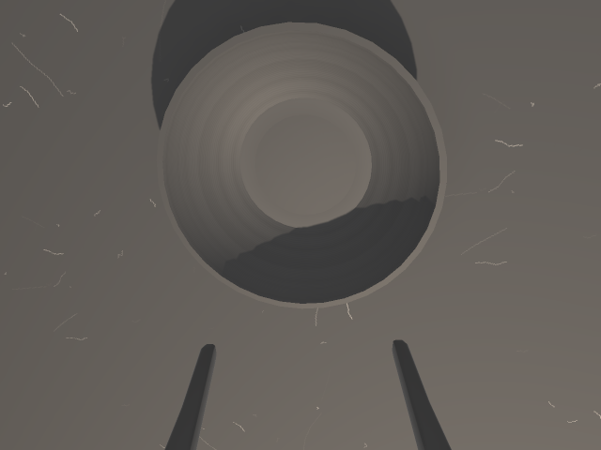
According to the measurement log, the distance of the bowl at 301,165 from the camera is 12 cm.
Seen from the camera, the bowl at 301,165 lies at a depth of 12 cm.
